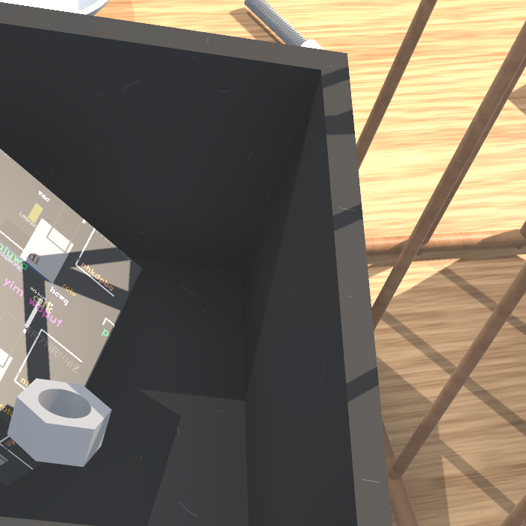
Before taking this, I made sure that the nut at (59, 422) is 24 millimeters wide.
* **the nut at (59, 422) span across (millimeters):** 24
